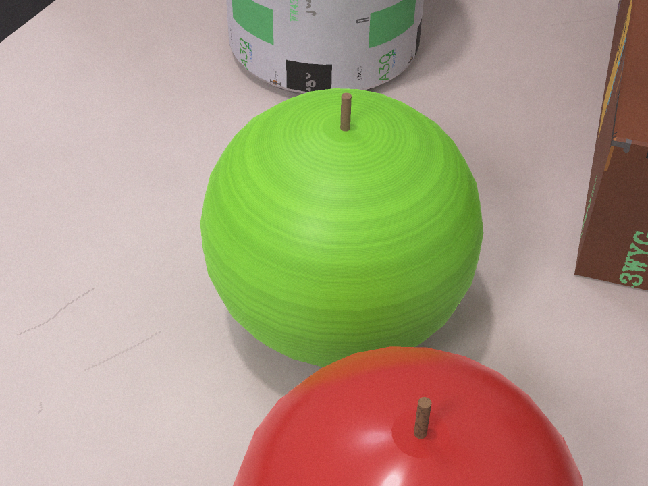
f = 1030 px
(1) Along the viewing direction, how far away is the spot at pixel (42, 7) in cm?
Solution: 41.8cm.
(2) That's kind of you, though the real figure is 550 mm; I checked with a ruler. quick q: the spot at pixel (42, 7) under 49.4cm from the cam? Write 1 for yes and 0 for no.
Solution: 0
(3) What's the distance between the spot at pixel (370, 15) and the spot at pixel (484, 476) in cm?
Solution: 26.7cm.
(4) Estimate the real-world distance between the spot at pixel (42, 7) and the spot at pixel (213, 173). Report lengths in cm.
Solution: 24.2cm.
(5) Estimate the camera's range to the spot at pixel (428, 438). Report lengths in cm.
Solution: 25.7cm.
